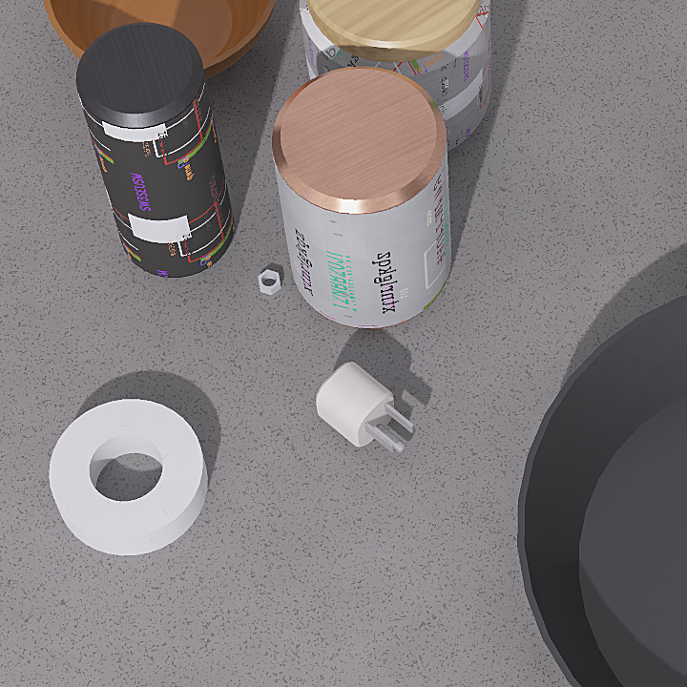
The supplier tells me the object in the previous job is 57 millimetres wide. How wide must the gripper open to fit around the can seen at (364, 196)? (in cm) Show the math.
Depth: about 98.6 cm
Edge pixels: (281, 202), (447, 192)
Span in the image = sqrt((447 - 281)^2 + (202 - 192)^2) = 166 px
Focal length: about 2310 px
Physical span = depth * span in the image / focal length = 98.6 * 166 / 2310 = 7.1 cm
